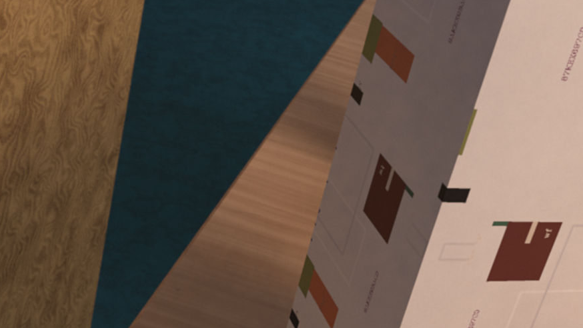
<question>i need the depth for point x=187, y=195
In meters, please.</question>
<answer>2.143 meters</answer>
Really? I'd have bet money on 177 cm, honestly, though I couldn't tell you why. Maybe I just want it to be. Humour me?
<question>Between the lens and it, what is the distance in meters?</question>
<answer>2.143 meters</answer>
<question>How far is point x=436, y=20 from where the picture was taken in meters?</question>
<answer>0.265 meters</answer>
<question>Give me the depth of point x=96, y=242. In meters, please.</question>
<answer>1.099 meters</answer>
